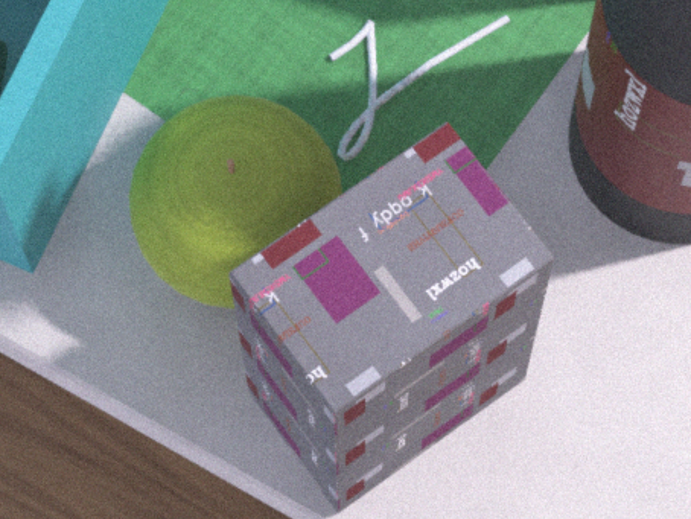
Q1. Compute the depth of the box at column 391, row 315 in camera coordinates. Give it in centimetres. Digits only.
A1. 88

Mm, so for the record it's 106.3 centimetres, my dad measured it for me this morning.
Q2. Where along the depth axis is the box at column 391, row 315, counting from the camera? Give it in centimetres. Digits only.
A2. 106.3

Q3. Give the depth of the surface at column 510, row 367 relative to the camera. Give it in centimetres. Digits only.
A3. 121.3

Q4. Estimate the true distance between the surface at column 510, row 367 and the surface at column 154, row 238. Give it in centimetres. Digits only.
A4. 17.3

